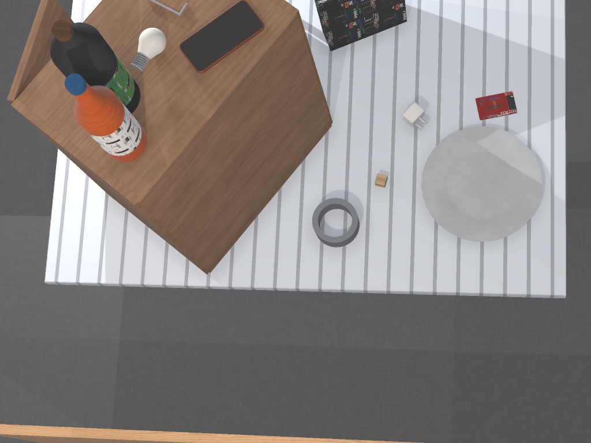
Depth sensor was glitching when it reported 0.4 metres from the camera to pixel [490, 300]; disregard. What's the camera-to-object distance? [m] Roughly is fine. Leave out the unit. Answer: 3.5
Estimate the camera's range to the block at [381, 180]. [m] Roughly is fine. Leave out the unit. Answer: 2.6
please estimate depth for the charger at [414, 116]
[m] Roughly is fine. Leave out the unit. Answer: 2.7
